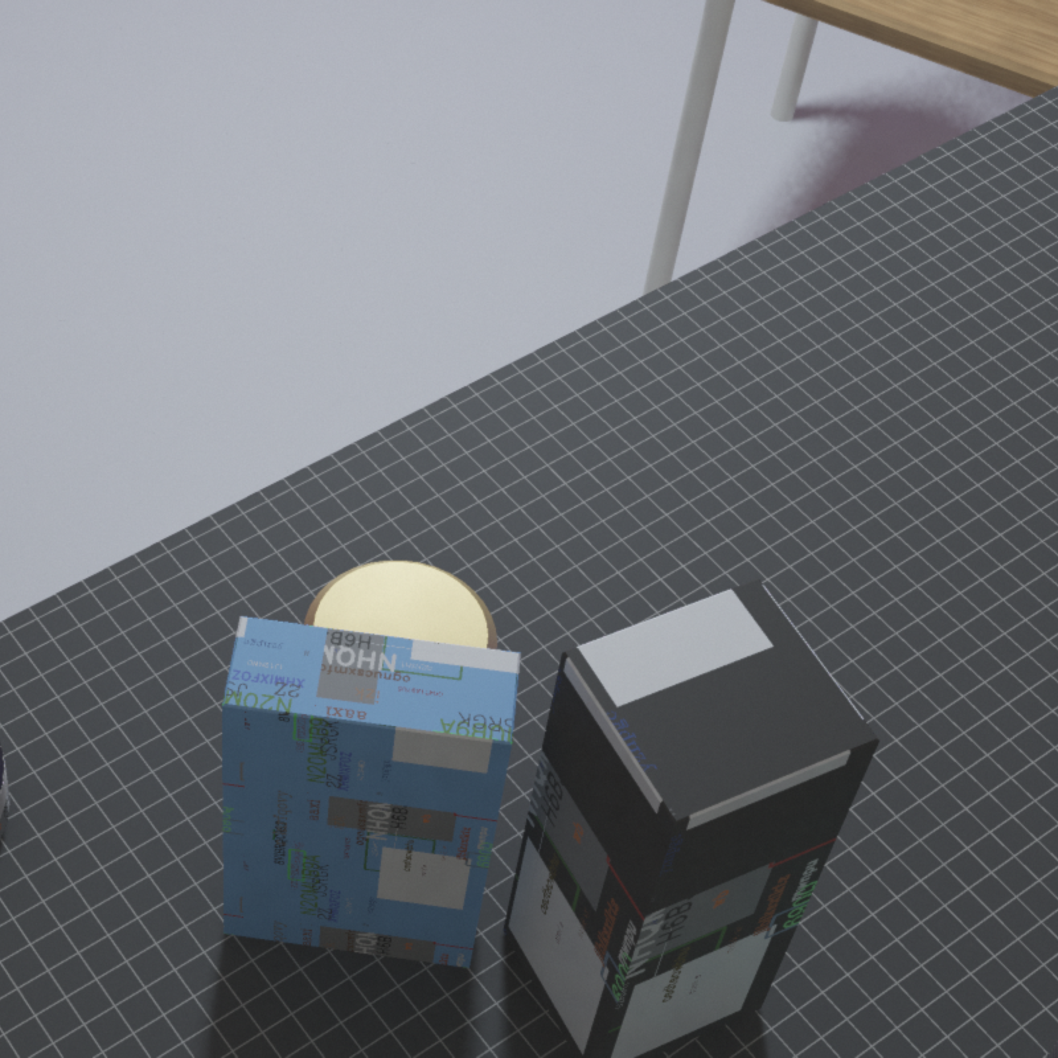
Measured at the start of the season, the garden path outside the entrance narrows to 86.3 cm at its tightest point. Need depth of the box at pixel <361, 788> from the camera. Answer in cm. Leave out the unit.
71.8
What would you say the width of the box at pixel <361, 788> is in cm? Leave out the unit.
9.8
